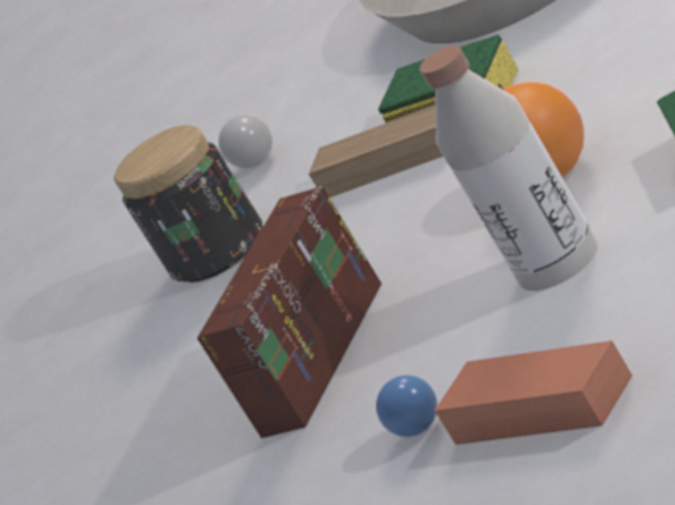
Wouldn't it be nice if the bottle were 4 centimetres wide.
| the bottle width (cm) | 6 |
